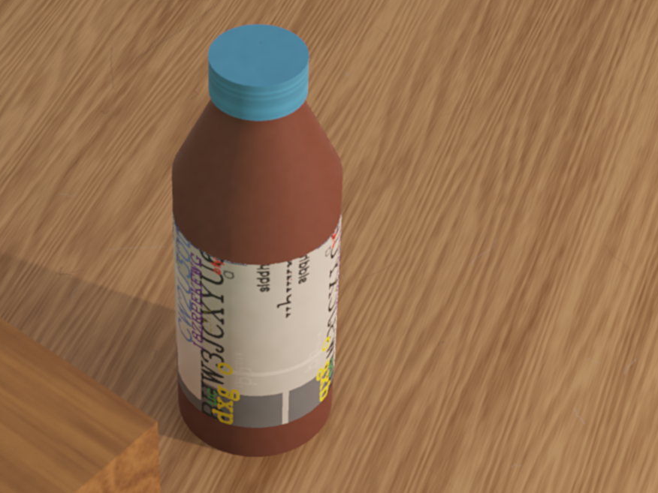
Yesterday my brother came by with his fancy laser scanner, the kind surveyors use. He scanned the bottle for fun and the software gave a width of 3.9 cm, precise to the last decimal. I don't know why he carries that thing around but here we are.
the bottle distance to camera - 44.4 cm.
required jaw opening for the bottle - 3.9 cm.
